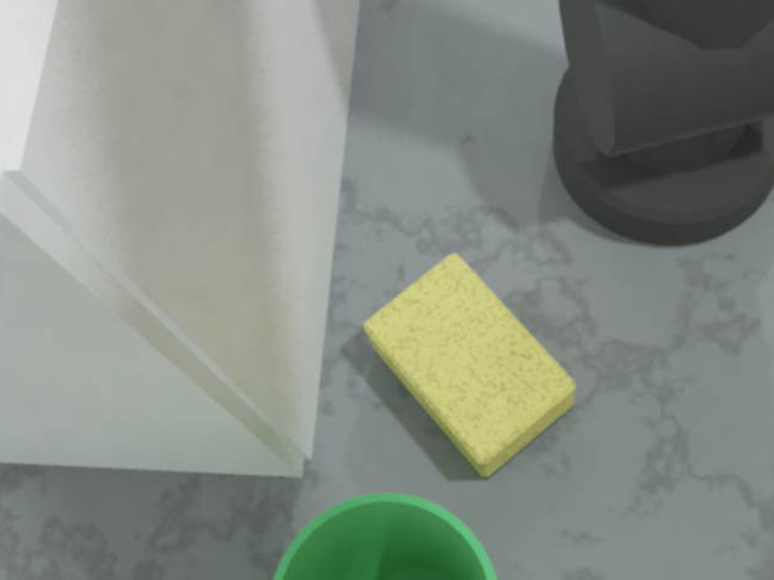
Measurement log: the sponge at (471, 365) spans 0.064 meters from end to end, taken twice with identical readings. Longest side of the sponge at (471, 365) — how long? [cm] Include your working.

Physical size ≈ 6.4 cm (as stated)
No estimate is needed, so the answer is 6.4 cm.
